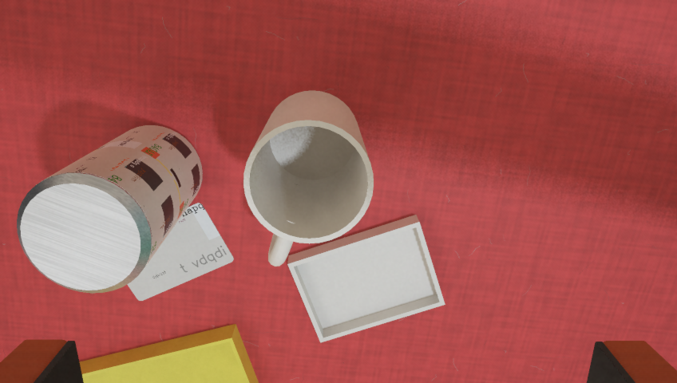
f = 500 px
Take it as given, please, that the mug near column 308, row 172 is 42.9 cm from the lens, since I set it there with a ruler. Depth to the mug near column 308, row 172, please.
42.9 cm
